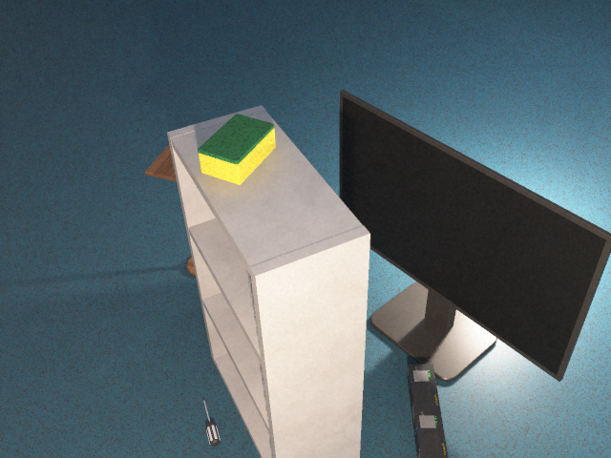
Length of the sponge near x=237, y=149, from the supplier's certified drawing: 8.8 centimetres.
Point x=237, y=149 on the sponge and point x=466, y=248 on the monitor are 42 centimetres apart.
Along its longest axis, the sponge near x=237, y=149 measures 8.8 centimetres.
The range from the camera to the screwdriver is 103.8 centimetres.
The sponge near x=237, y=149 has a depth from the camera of 76 centimetres.
